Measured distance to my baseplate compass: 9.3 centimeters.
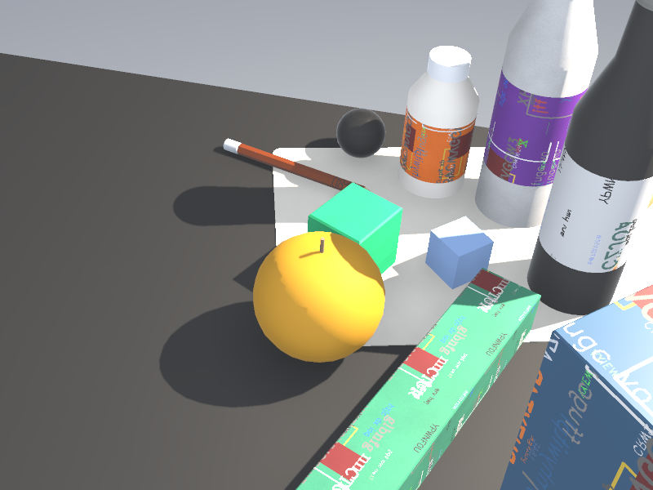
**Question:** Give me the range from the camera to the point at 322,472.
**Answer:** Roughly 44.6 centimeters from the viewpoint.

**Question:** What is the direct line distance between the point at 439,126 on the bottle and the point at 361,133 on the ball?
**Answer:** 7.5 centimeters

